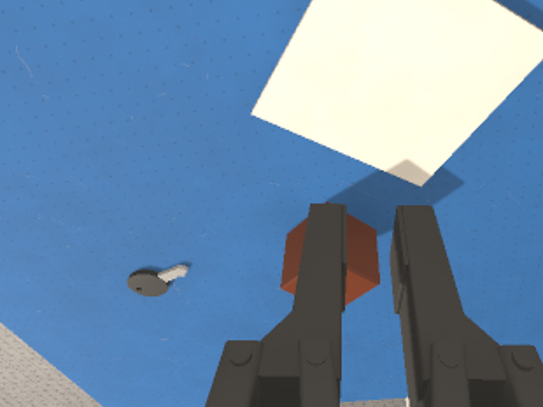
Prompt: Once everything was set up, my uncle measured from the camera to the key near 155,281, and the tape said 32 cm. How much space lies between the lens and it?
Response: 32 cm

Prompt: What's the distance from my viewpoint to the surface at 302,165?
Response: 23.3 cm

